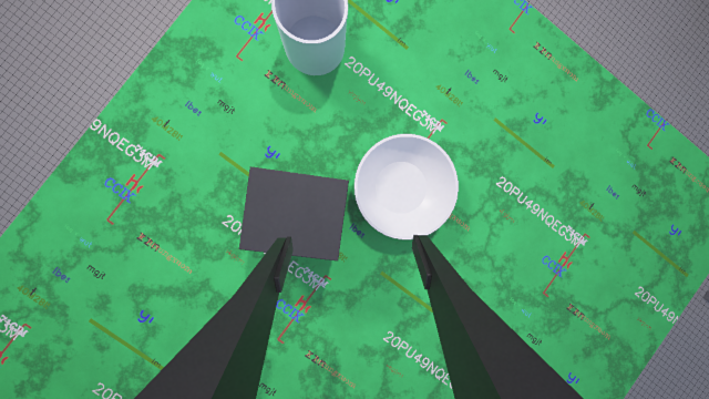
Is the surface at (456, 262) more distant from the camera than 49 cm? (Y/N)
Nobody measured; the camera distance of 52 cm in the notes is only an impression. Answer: N
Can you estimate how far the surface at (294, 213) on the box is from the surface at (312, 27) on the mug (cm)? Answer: 25 cm
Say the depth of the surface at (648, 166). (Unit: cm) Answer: 40 cm
